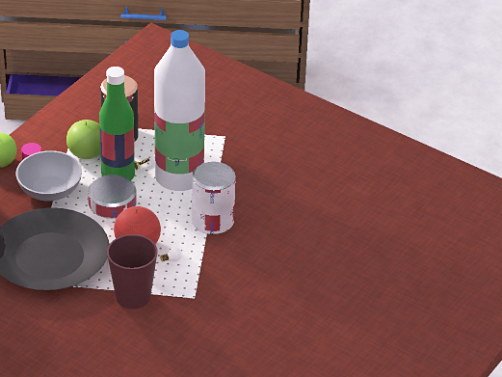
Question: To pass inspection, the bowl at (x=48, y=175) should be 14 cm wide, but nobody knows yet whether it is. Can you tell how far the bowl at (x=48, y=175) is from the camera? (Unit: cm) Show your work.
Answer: Real size ≈ 11.4 cm
Edges: (16, 175), (81, 175)
Apparent size = 81 − 16 = 65 px
Focal length ≈ 1840 px
Distance from the camera = focal length × real size ÷ apparent size = 1840 × 11.4 ÷ 65 = 322.7 cm
